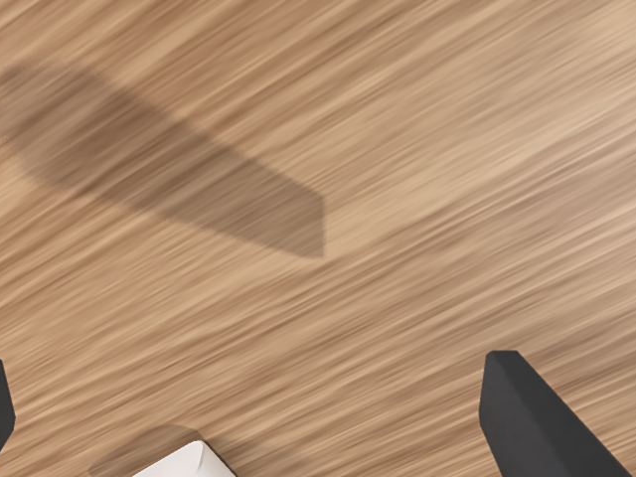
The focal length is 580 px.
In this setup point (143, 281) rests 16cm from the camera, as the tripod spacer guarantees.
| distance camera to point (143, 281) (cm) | 16 |
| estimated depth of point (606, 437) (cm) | 18.4 |
